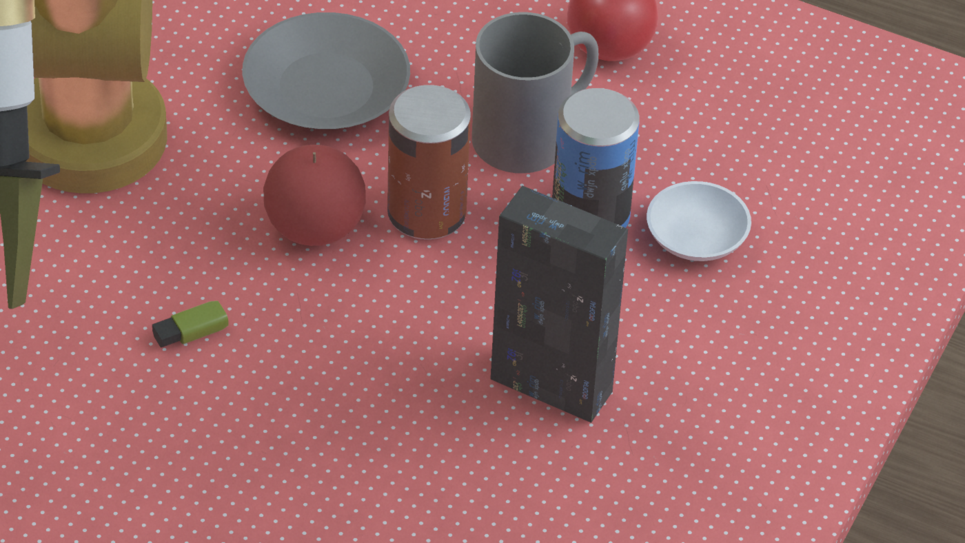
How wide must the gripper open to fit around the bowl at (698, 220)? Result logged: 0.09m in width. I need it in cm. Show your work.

Actual size ~ 9.0 cm (from the question)
So the width is 9.0 cm.
